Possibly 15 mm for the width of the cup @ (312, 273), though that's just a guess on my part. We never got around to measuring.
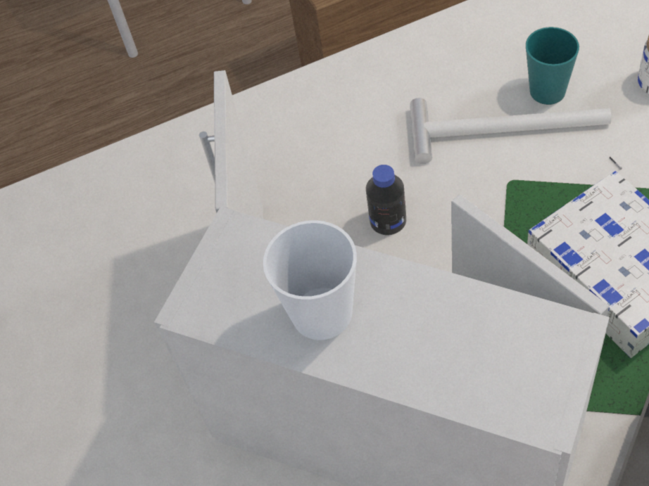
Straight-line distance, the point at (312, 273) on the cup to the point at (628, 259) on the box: 494 mm.
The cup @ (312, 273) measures 87 mm across.
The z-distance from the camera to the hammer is 1545 mm.
